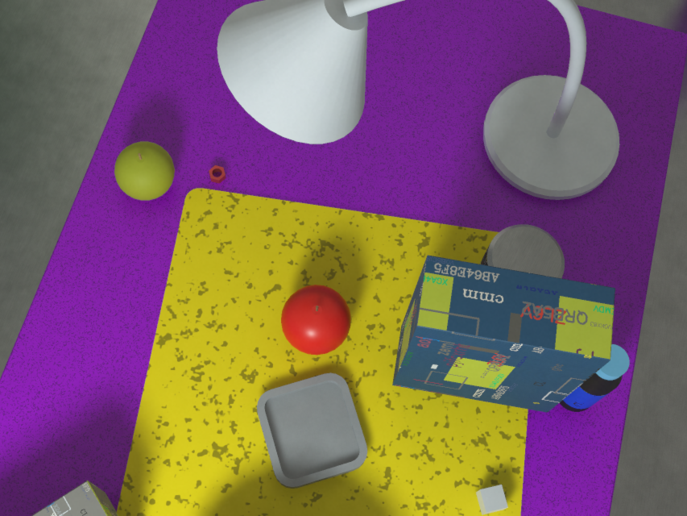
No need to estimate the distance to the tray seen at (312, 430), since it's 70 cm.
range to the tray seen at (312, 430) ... 70 cm
